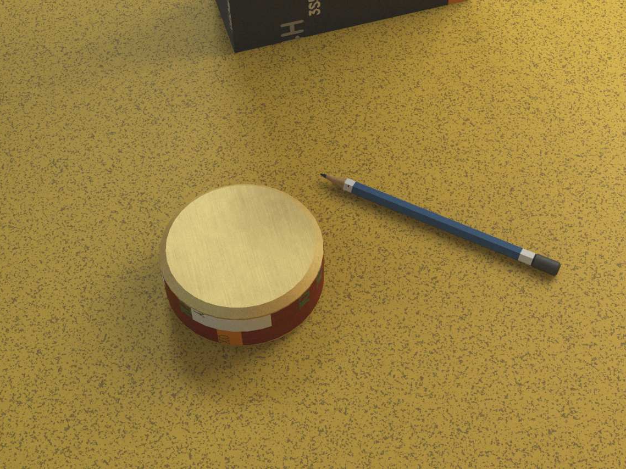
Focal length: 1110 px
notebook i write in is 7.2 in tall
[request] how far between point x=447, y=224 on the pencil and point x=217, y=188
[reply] About 5 in
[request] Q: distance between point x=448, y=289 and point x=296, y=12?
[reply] About 8.2 in
